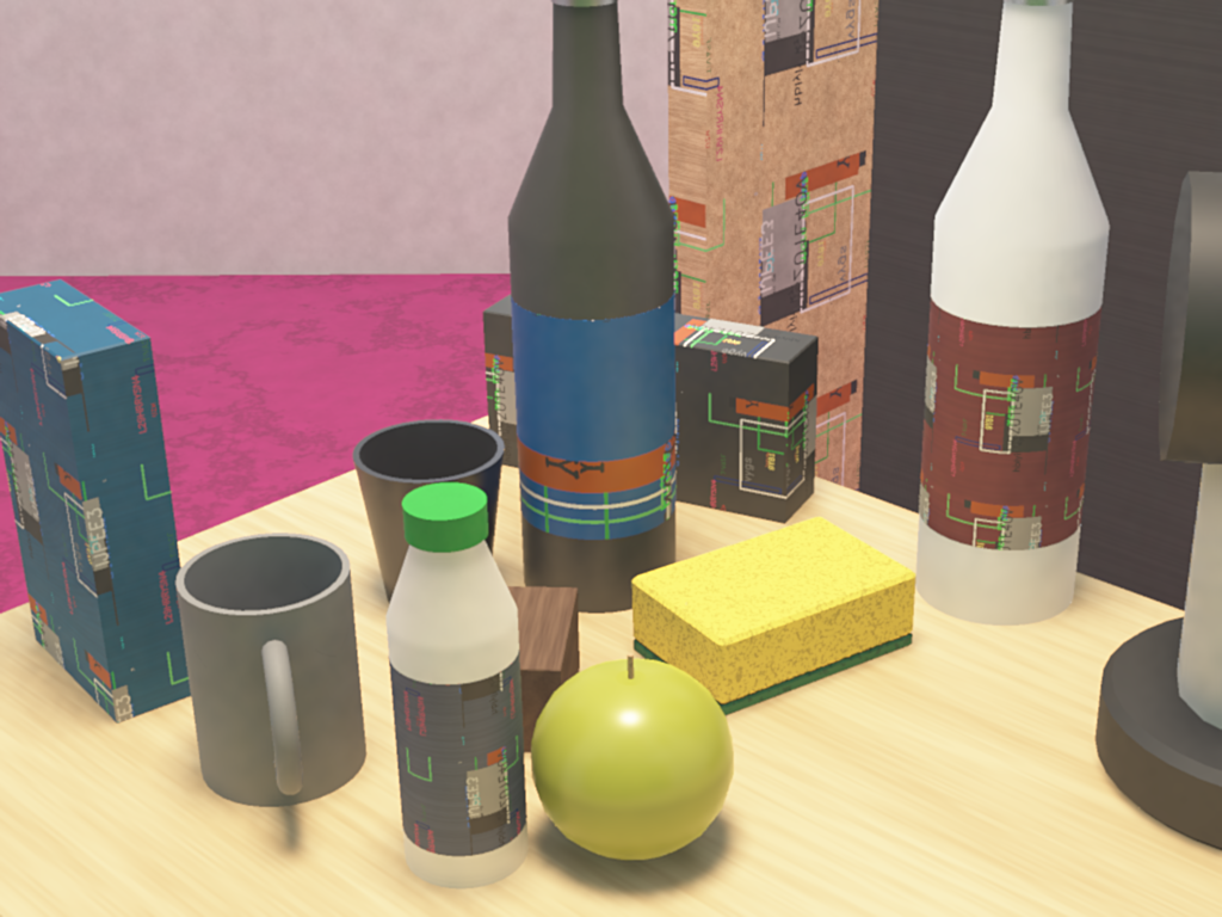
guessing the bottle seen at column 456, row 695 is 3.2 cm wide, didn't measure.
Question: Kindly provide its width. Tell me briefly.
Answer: Probably around 4.7 cm.

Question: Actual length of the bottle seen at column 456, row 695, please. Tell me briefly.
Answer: Maybe 15.7 cm.

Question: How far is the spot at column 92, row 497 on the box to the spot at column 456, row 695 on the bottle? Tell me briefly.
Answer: About 20 cm, straight-line.

